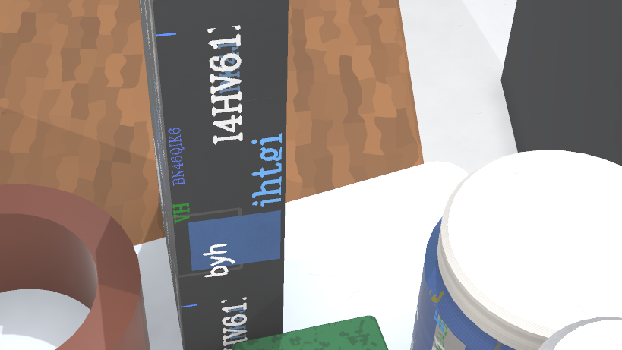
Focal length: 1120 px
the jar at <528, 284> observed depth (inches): 13.7
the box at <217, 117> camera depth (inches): 13.7
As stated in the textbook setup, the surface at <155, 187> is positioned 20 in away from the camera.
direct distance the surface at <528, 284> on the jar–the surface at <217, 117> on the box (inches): 4.2
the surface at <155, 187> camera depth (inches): 20
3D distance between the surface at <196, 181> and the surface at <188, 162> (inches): 0.4
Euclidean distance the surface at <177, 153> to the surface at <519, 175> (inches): 4.5
